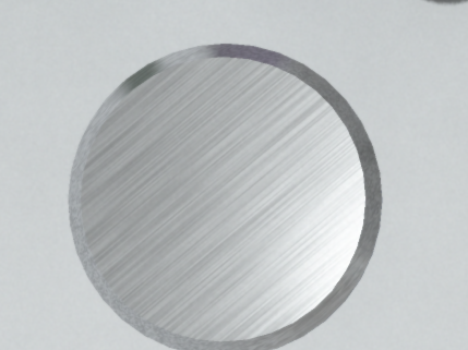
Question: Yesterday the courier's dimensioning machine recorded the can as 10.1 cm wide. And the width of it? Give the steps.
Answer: Physical size = 10.1 cm (as stated)
There's nothing to calculate: the width is 10.1 cm.
